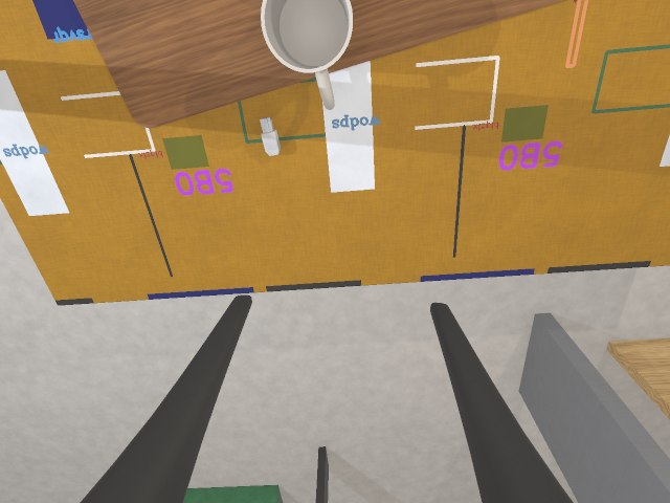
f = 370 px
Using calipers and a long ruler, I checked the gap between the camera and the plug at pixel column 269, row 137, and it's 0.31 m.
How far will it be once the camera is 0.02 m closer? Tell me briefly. That comes to 0.29 m.
